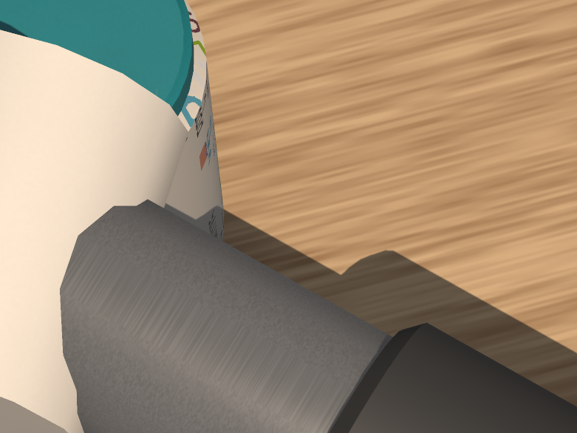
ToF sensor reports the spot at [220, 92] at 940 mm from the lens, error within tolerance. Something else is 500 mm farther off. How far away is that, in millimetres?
1440
